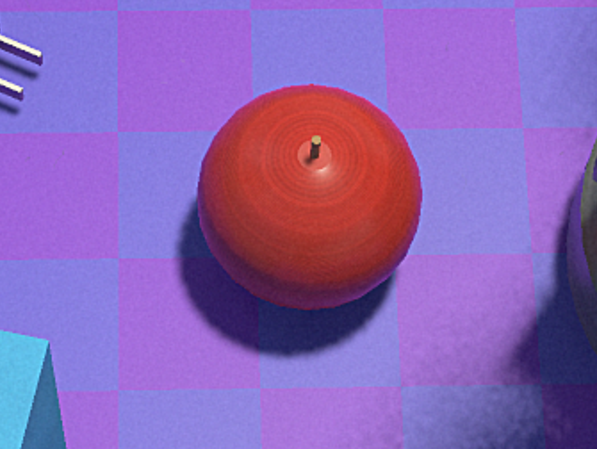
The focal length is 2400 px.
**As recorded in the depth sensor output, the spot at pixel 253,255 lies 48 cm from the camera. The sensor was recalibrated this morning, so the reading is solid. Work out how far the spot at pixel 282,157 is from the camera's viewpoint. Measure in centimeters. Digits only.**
47.7

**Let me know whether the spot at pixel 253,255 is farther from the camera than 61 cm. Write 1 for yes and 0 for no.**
0

